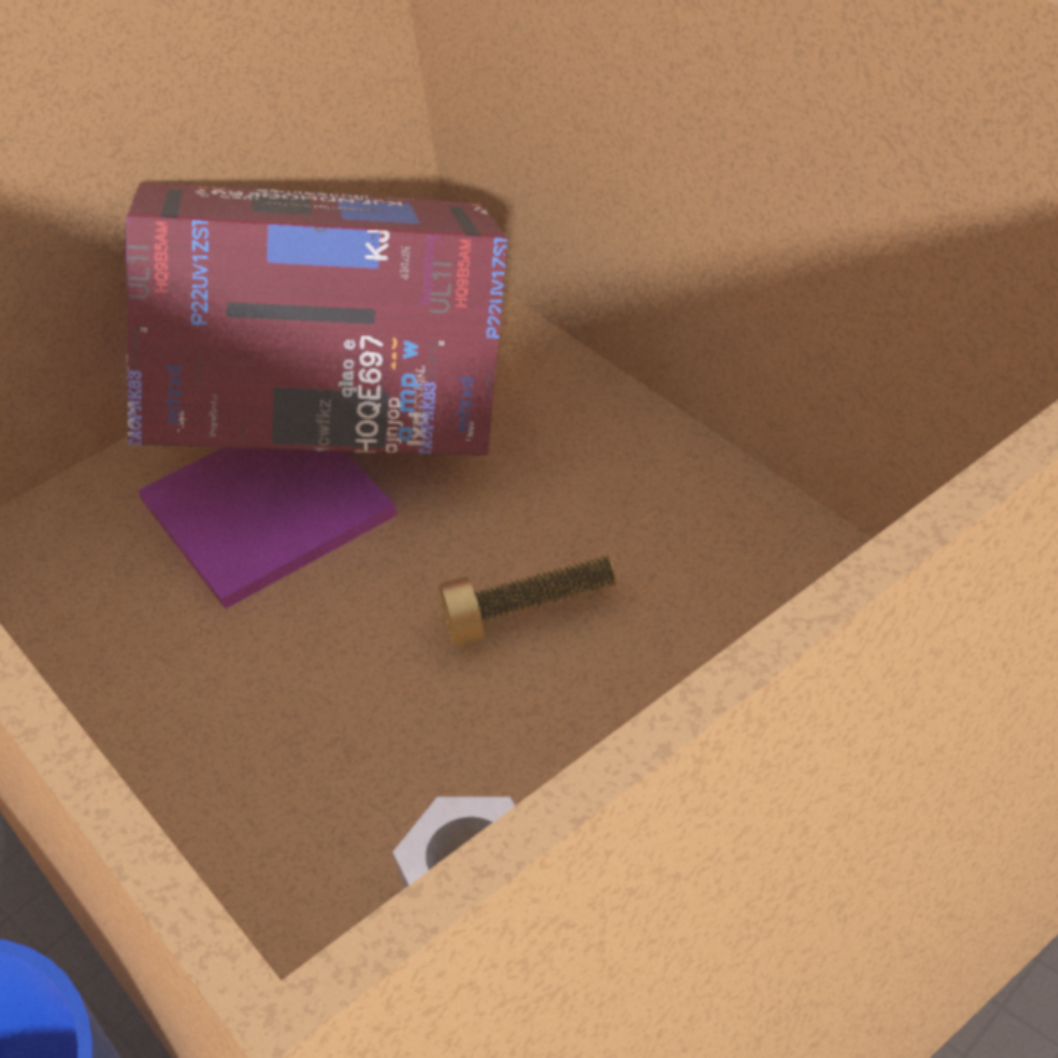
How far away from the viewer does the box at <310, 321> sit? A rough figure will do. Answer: Estimated at 53 centimetres.
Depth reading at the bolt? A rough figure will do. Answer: It's about 53 centimetres away.
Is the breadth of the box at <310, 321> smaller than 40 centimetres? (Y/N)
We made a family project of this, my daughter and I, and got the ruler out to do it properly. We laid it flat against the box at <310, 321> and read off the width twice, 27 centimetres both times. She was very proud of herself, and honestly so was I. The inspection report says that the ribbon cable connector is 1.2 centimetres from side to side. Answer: Y
